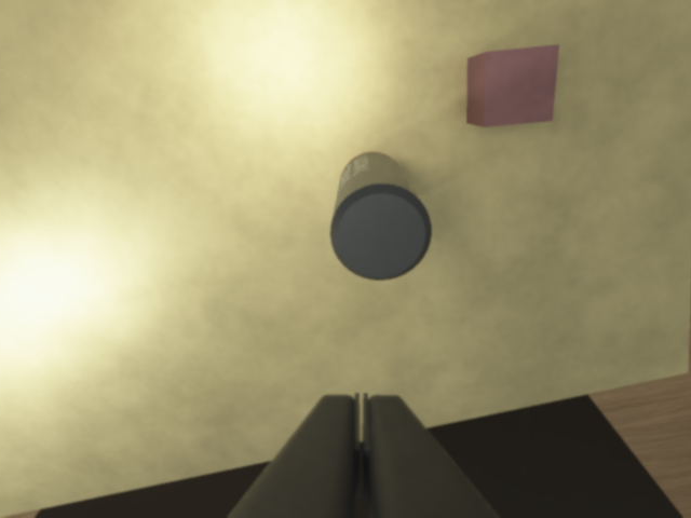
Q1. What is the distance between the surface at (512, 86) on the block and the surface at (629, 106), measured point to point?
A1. The 3D distance between the surface at (512, 86) on the block and the surface at (629, 106) comes to 118 mm.

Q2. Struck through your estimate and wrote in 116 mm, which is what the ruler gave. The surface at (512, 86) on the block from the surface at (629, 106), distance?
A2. The segment joining the surface at (512, 86) on the block and the surface at (629, 106) has a length of 116 mm.

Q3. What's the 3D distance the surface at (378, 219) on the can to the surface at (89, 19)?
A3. As the crow flies, the surface at (378, 219) on the can to the surface at (89, 19) is 261 mm.

